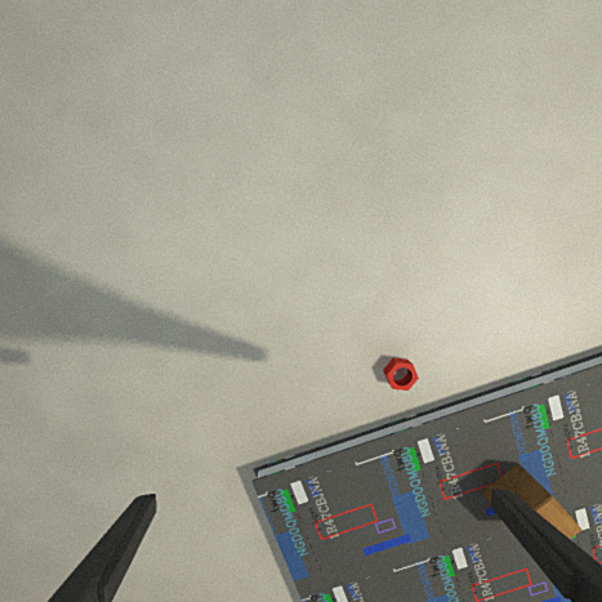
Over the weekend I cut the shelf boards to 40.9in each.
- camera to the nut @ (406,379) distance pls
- About 6.5in from the camera.
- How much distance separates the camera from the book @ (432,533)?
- Maybe 6.8in.
